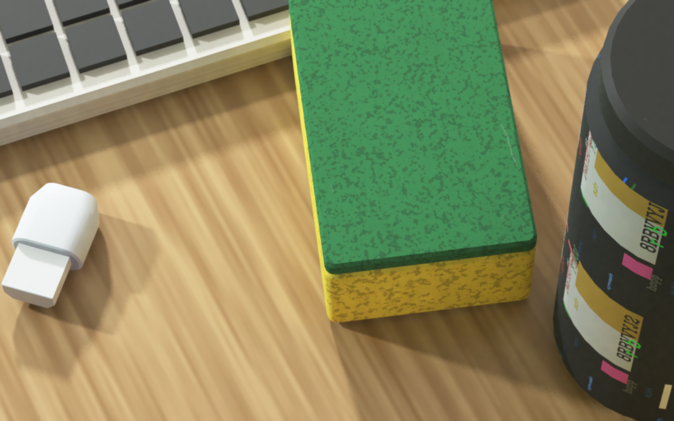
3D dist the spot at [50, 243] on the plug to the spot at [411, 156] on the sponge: 11.5 cm
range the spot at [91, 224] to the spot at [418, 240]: 10.7 cm
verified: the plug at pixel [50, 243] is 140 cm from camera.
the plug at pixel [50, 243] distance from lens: 140 cm
